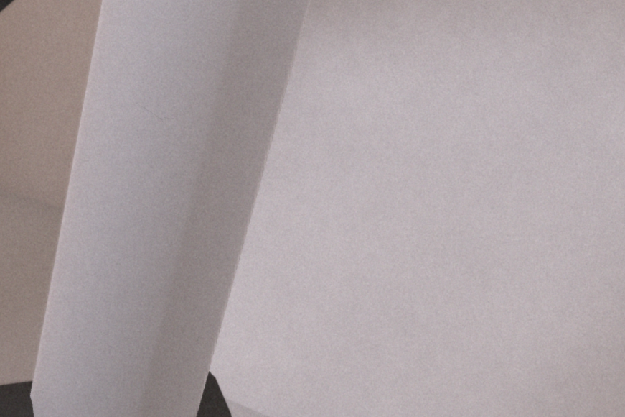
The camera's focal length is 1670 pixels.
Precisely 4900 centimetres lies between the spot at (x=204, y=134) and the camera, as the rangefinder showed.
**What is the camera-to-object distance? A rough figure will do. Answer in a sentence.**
I think there's been a mix-up: it looks like 46 centimetres, not 4900 centimetres.

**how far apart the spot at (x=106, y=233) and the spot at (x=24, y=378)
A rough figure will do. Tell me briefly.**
Approximately 266 centimetres.

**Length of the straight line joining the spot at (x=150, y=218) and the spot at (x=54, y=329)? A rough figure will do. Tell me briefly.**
Around 7 centimetres.

